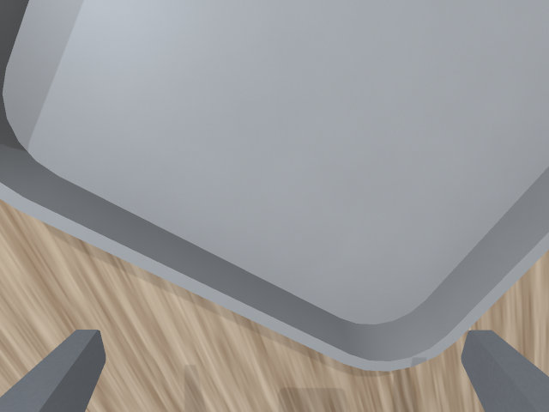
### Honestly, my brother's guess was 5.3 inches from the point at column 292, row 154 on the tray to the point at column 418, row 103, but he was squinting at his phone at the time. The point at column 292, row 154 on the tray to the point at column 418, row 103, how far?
Approximately 2.1 inches

